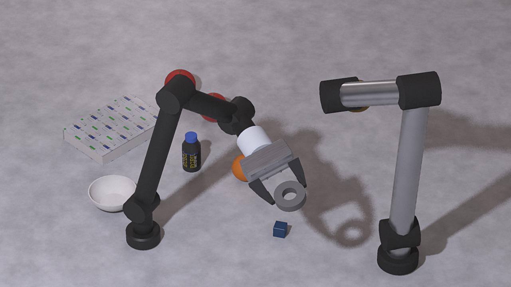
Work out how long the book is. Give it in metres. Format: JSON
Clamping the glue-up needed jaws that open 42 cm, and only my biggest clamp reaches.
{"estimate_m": 0.23}
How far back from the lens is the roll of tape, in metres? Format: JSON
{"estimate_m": 3.63}
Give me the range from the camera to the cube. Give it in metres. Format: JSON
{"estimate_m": 3.98}
